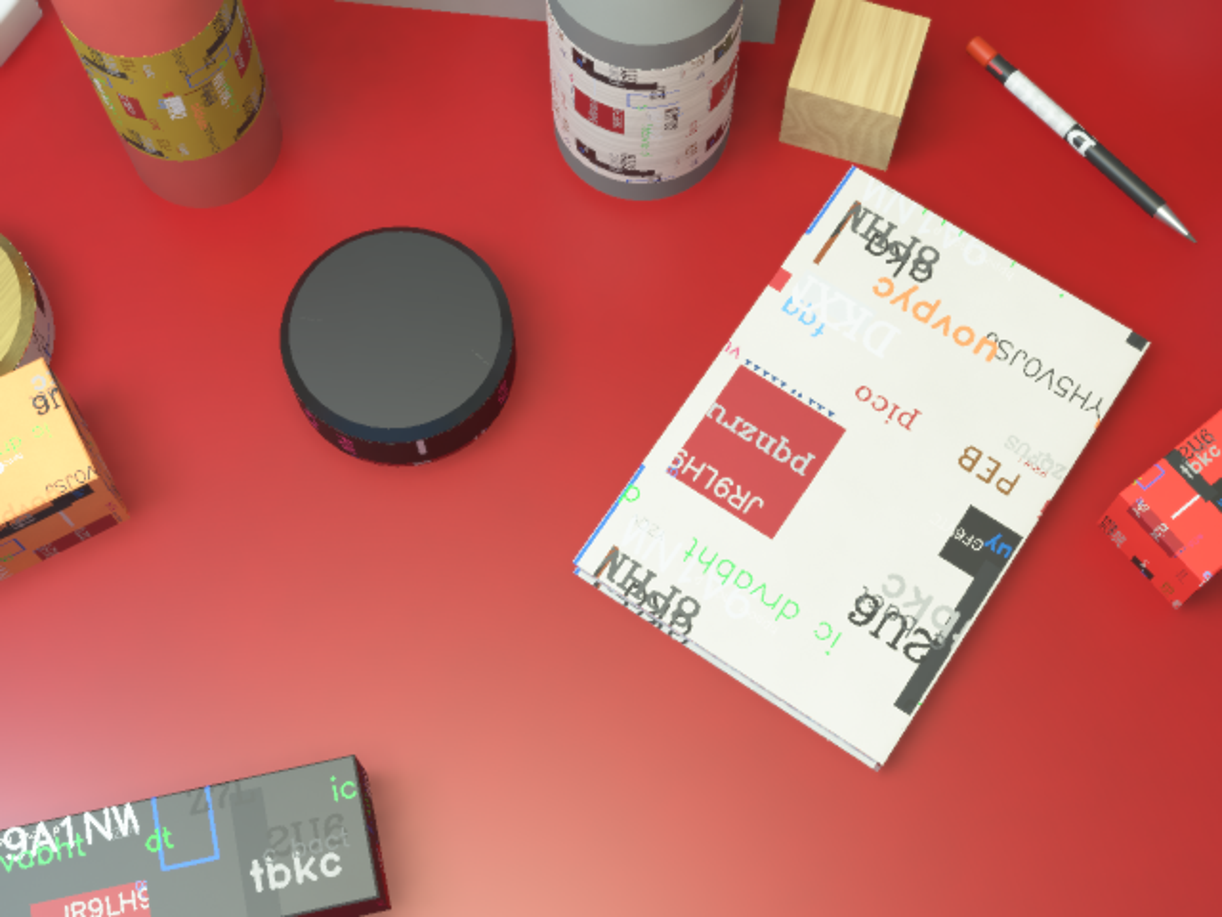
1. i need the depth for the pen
779 millimetres
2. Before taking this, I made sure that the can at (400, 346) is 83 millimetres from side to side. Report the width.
83 millimetres
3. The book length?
191 millimetres
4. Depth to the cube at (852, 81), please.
744 millimetres
